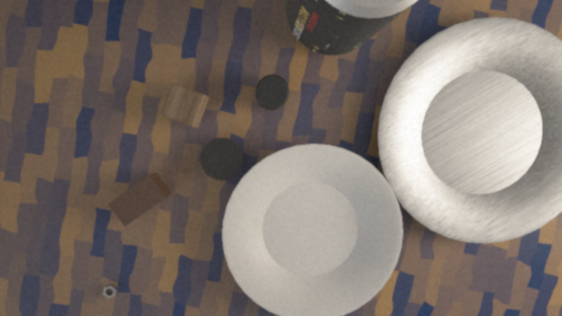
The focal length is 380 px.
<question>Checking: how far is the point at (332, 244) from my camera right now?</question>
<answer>31.3 cm</answer>
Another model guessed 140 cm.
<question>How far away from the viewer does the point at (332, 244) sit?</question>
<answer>31.3 cm</answer>
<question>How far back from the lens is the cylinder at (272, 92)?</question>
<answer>27.8 cm</answer>
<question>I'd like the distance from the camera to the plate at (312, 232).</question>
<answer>31.1 cm</answer>
